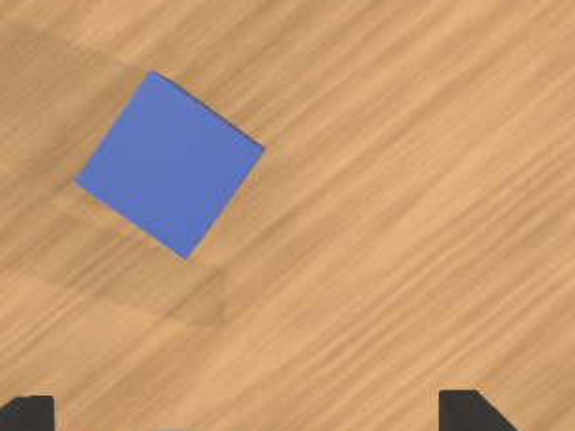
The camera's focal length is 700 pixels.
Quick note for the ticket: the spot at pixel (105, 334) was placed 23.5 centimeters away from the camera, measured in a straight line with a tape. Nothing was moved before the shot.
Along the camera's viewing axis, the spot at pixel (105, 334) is 23.5 centimeters out.
